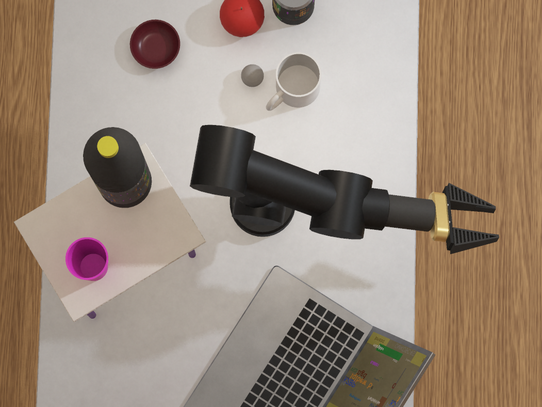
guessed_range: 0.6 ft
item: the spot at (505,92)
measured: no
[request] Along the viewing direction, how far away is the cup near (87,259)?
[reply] 10 ft from the camera.
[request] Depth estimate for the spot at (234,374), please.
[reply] I'd say 10.5 ft.
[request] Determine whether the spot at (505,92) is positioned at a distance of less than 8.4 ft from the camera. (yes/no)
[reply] No.
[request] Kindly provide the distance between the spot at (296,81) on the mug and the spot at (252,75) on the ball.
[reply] Around 0.3 ft, point to point.
